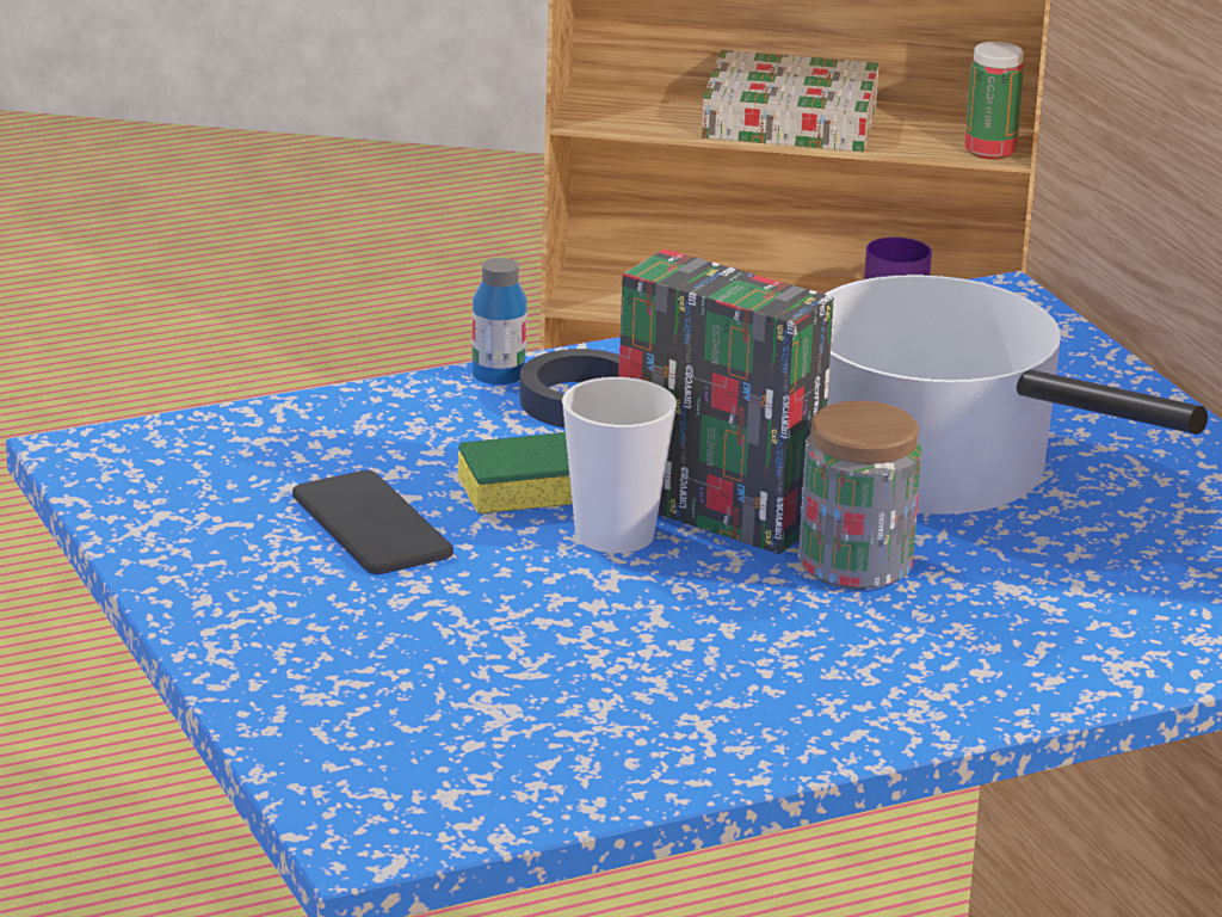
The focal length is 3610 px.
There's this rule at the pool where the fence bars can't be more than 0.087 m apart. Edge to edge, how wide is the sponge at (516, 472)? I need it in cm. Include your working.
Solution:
Distance ≈ 278.9 cm
Endpoints: (460, 479), (568, 468)
Size in the image = √((568 − 460)² + (479 − 468)²) = 109 px
True size = distance × size in the image ÷ focal length = 278.9 × 109 ÷ 3610 = 8.4 cm
